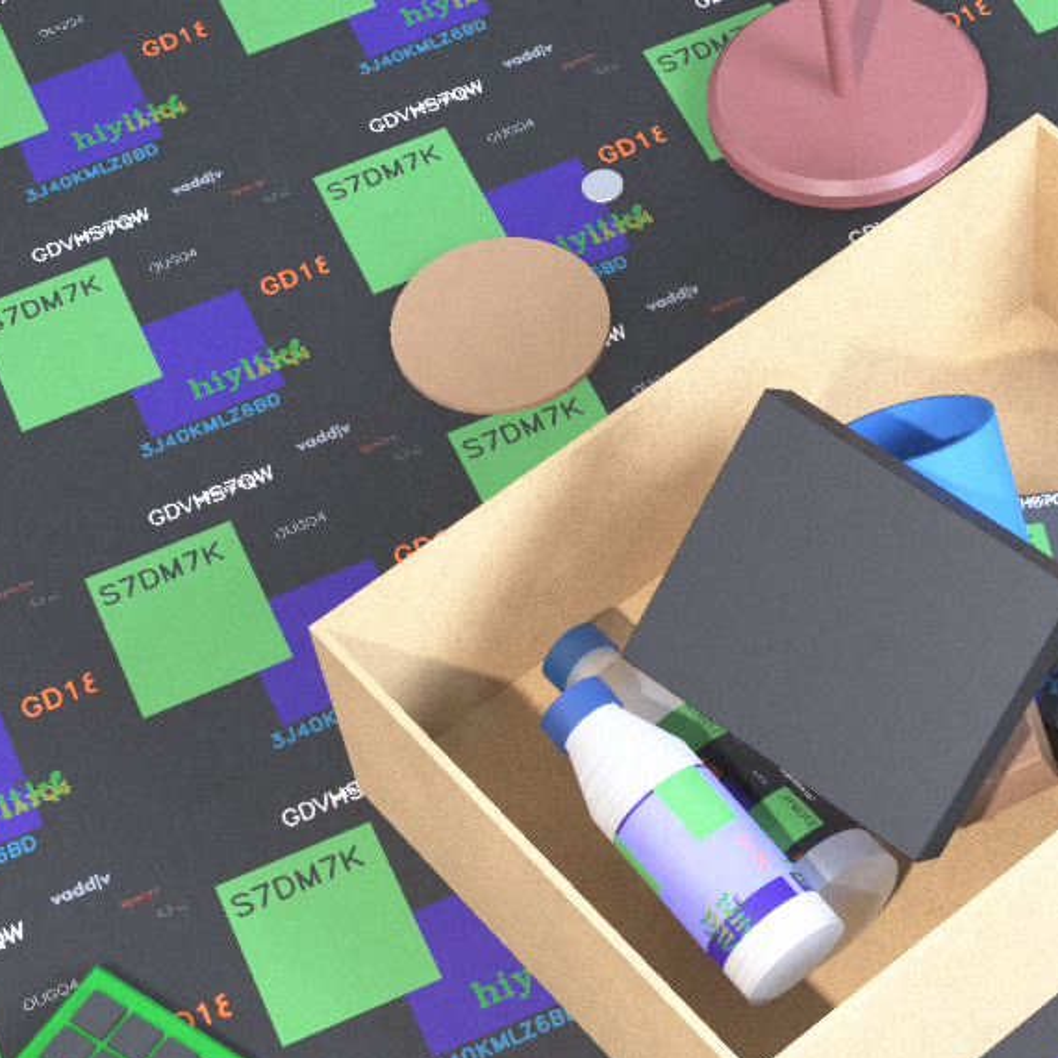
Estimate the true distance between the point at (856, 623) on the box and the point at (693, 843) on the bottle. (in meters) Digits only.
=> 0.101
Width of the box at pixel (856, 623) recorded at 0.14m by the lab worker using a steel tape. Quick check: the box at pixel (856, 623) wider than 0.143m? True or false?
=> False.
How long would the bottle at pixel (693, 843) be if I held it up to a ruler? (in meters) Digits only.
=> 0.136
